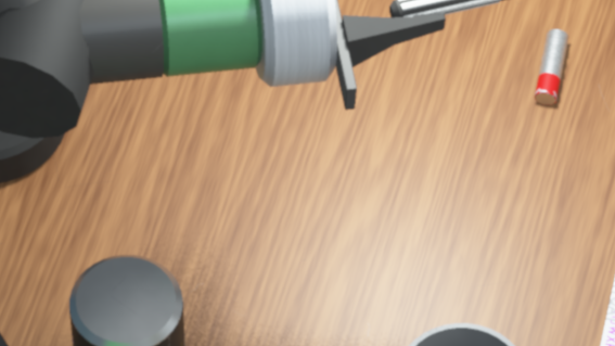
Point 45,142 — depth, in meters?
The depth of point 45,142 is 2.48 m.
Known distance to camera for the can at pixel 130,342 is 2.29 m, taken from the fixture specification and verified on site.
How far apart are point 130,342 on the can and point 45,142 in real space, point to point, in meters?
From point 130,342 on the can to point 45,142 it is 0.23 m.
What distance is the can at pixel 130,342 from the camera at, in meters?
The can at pixel 130,342 has a depth from the camera of 2.29 m.
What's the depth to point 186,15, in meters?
The range from the camera to point 186,15 is 2.24 m.
